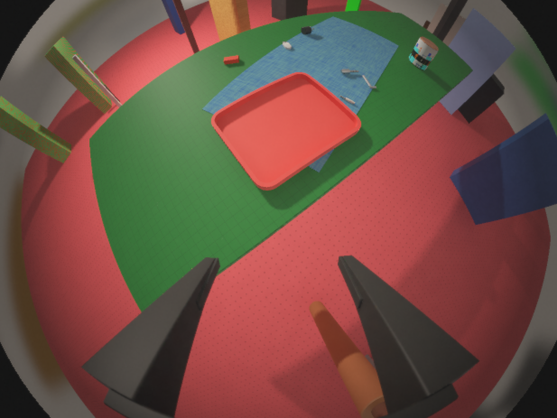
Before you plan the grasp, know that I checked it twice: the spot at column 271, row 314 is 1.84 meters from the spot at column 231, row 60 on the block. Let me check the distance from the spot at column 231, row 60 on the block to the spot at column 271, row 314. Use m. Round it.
1.84

